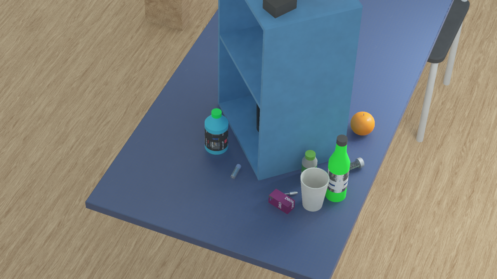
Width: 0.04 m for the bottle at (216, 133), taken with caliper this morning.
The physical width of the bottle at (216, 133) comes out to 0.04 m.
